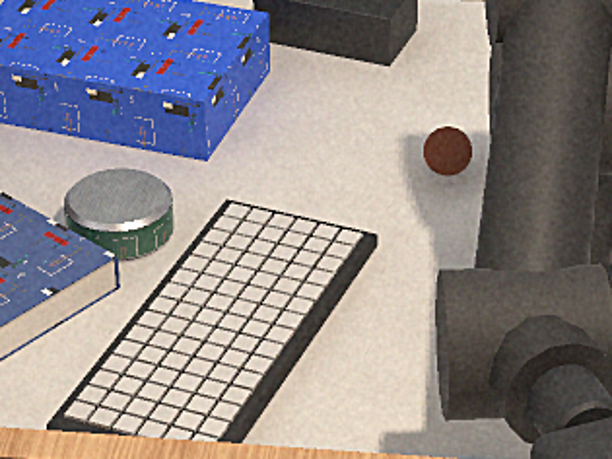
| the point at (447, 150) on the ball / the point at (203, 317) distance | 0.3 metres |
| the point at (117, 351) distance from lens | 1.7 metres |
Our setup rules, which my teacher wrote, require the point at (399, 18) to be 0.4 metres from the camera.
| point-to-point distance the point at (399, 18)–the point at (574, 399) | 0.7 metres |
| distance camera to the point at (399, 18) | 2 metres |
